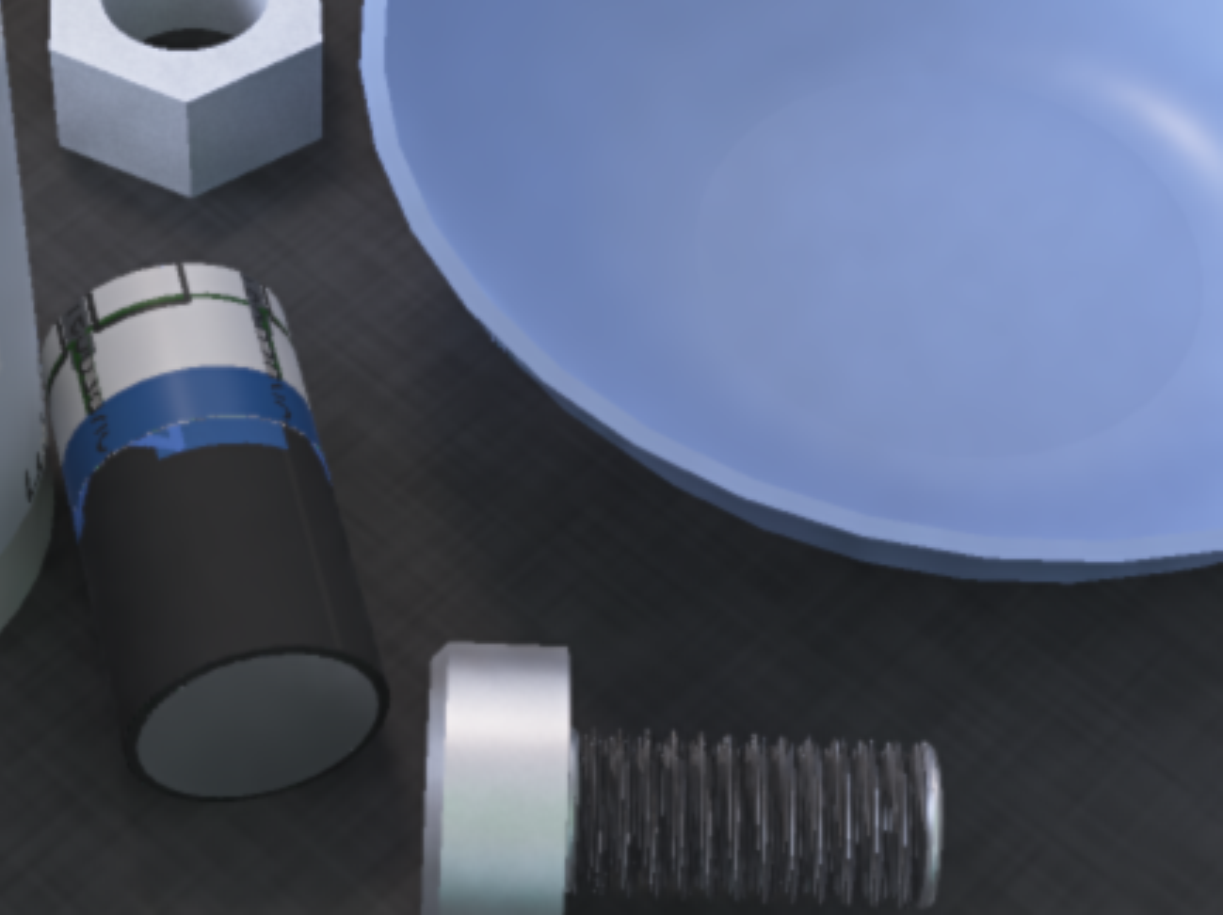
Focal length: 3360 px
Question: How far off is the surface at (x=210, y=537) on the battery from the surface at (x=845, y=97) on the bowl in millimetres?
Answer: 137

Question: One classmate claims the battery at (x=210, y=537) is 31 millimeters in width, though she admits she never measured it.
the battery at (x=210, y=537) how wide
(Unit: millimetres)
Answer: 32

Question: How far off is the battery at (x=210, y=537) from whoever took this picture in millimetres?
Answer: 403

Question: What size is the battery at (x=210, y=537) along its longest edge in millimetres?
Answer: 68

